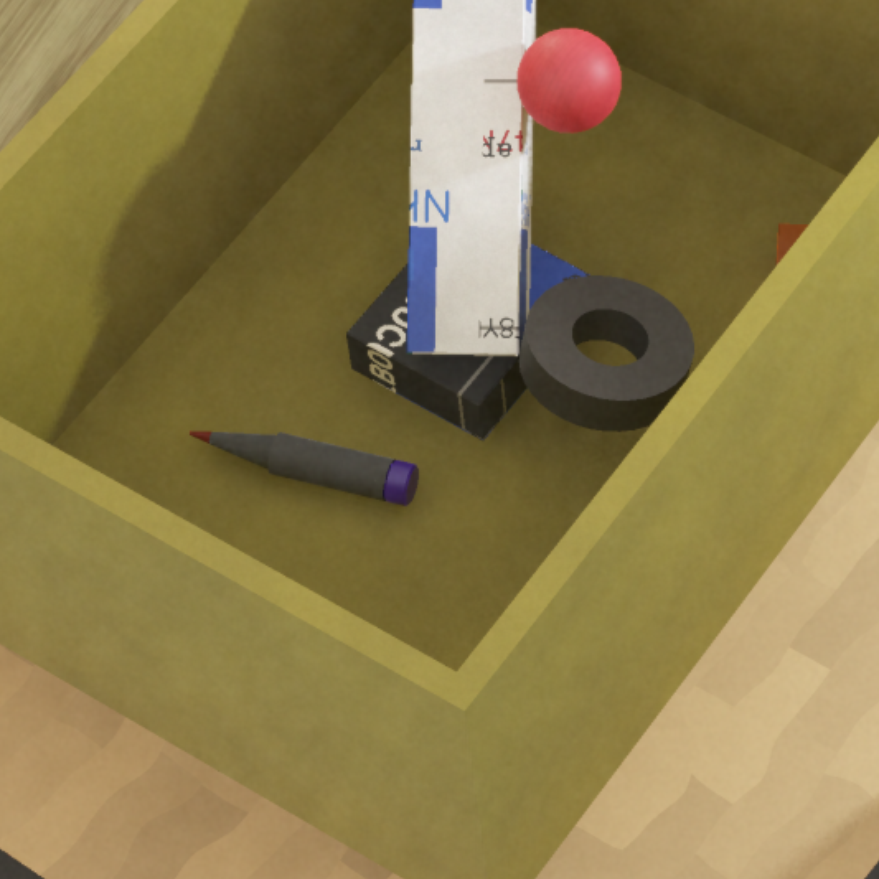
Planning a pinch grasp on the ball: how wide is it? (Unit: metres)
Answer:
0.04
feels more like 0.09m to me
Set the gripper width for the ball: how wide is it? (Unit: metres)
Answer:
0.04
